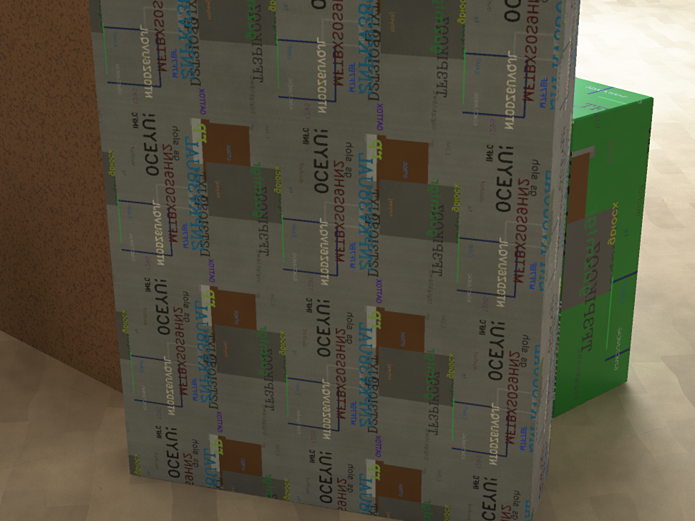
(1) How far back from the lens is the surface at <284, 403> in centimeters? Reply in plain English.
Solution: The scene depth at the surface at <284, 403> is 57.7 cm.
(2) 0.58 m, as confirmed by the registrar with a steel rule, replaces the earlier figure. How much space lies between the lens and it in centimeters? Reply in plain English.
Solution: The range from the camera to the surface at <284, 403> is 58 cm.
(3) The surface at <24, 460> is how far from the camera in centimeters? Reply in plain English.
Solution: Seen from the camera, the surface at <24, 460> lies at a depth of 63.9 cm.
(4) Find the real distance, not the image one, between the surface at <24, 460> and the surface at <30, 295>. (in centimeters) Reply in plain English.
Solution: The segment joining the surface at <24, 460> and the surface at <30, 295> has a length of 13.1 cm.
